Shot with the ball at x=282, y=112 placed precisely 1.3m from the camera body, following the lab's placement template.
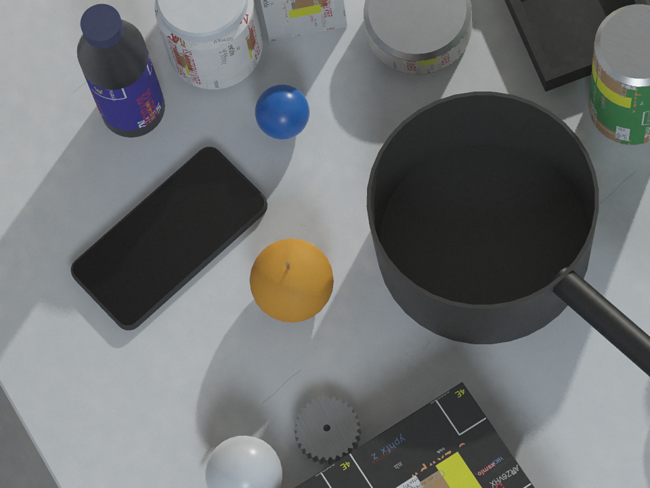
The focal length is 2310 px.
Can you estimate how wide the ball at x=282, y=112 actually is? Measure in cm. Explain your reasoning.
Distance ≈ 130.0 cm (your figure)
Edge pixels: (254, 112), (309, 112)
Apparent size = 309 - 254 = 55 px
Real size = distance · apparent size / focal length = 130.0 · 55 / 2310 = 3.1 cm
